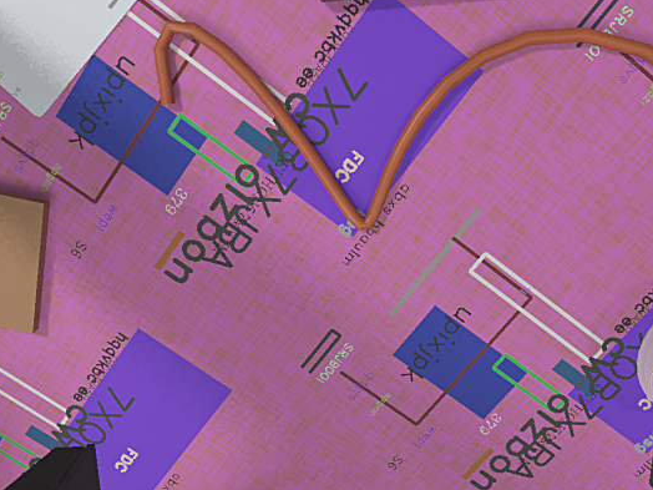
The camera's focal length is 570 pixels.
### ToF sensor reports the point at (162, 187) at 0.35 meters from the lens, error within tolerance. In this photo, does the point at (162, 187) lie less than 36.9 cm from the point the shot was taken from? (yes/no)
Yes

